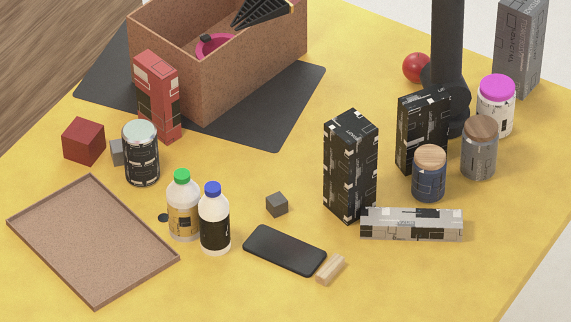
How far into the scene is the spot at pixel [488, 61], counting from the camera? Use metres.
about 3.7 m

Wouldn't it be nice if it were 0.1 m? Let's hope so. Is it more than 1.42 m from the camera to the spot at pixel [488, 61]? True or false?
true

